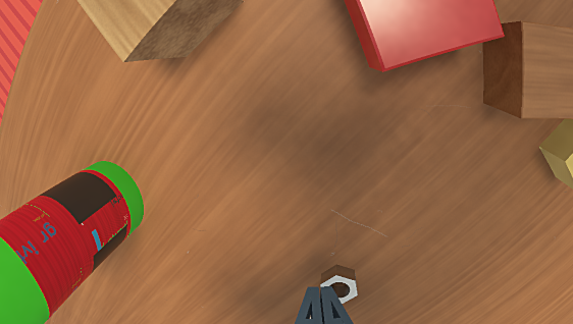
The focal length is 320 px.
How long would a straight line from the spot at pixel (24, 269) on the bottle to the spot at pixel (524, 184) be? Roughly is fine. 24 cm.
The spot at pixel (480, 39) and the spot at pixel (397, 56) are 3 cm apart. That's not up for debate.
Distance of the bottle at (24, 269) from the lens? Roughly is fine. 9 cm.
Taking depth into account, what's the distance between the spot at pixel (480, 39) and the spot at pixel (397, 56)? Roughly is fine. 3 cm.
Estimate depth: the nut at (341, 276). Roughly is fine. 16 cm.
